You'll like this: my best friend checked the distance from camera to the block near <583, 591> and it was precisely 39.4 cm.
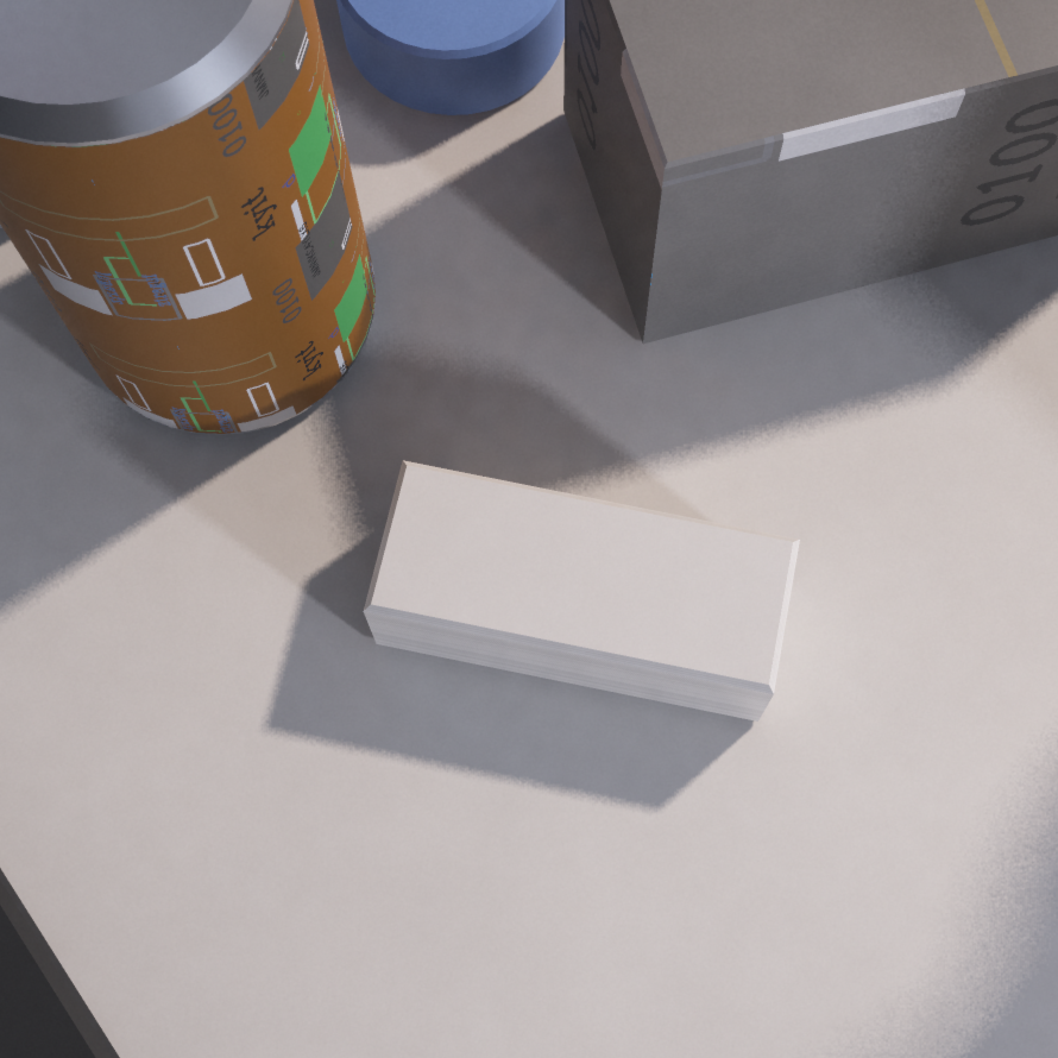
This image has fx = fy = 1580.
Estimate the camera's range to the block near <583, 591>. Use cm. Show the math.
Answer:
Depth = 39.4 cm (as stated)
So the depth is 39.4 cm.
